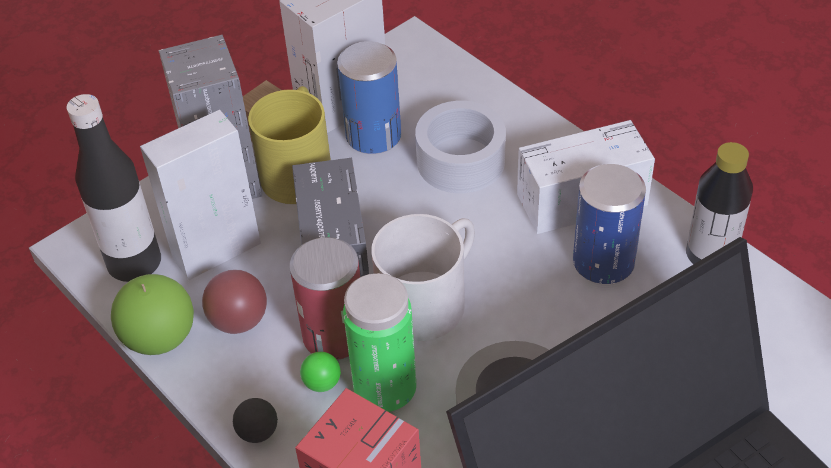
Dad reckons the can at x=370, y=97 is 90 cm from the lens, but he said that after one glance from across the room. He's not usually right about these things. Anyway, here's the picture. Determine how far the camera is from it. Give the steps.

True size ≈ 13.1 cm
Endpoints: (365, 42), (375, 153)
Apparent size = √((375 − 365)² + (153 − 42)²) = 111 px
Focal length ≈ 1220 px
Depth = focal length × true size / apparent size = 1220 × 13.1 / 111 = 144.0 cm
